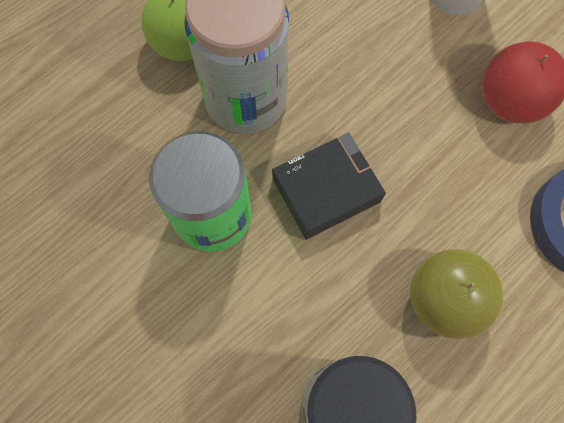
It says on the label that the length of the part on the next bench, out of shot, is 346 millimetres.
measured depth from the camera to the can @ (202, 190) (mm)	416
